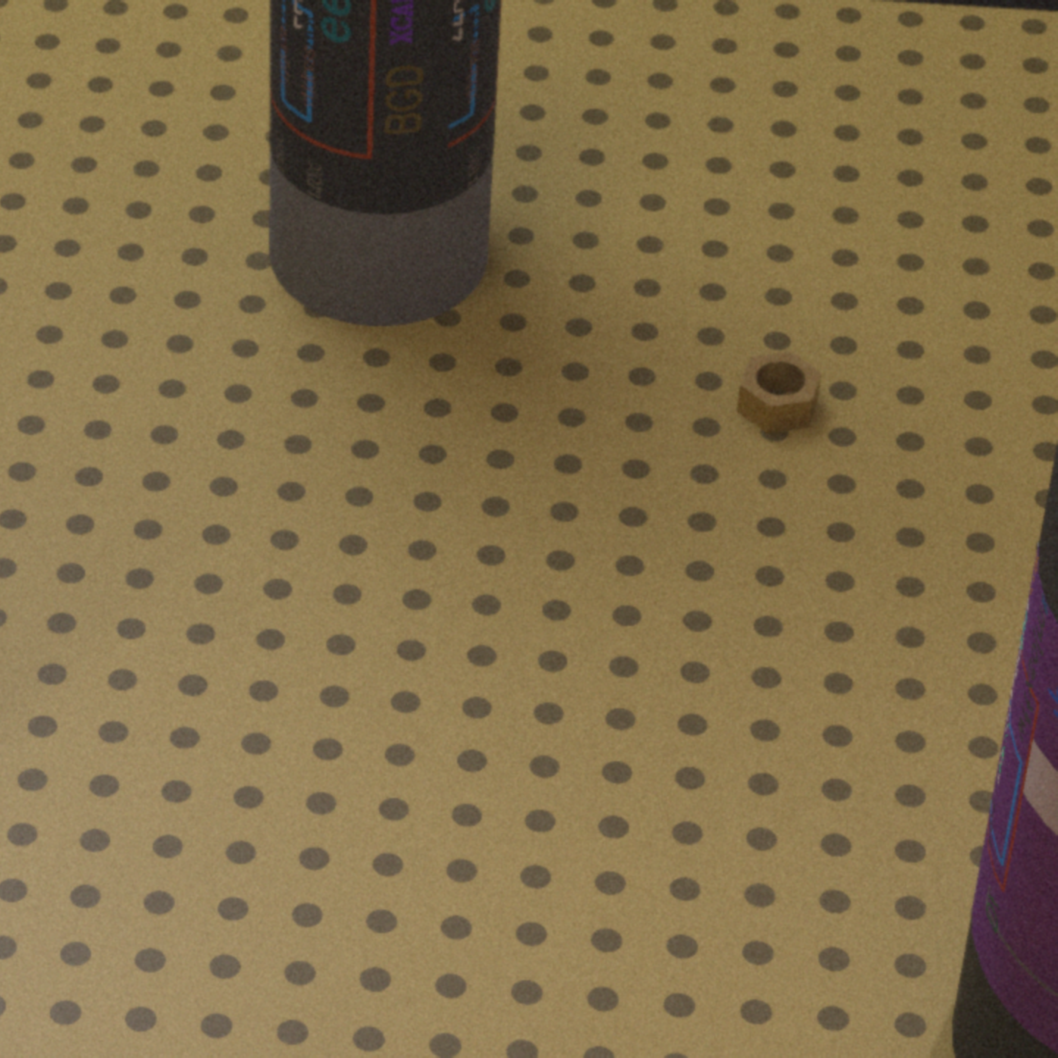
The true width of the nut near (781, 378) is 2.1cm.
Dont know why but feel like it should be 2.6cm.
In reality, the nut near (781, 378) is 2.1cm wide.
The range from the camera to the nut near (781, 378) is 116.2cm.
